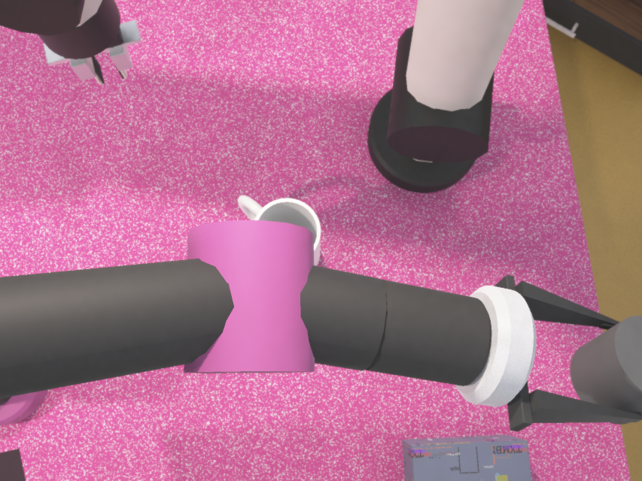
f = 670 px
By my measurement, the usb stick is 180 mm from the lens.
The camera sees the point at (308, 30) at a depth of 814 mm.
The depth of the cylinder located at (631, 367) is 399 mm.
